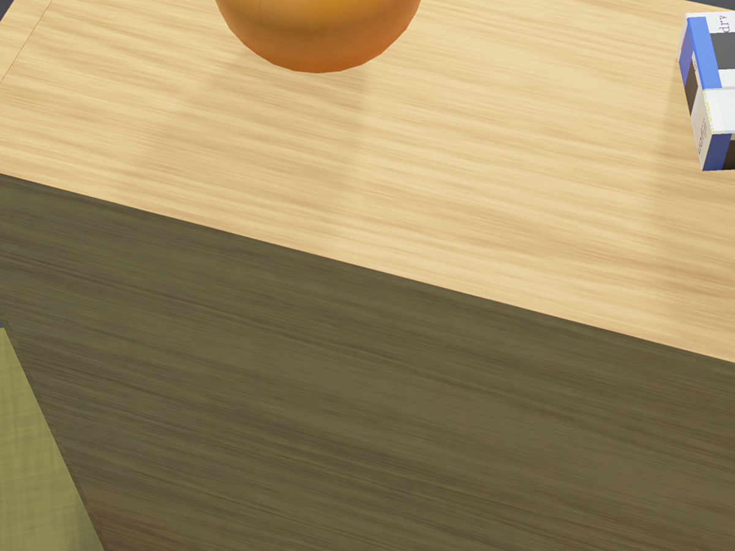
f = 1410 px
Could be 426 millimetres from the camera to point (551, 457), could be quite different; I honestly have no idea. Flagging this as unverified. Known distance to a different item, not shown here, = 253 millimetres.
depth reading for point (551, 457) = 585 millimetres
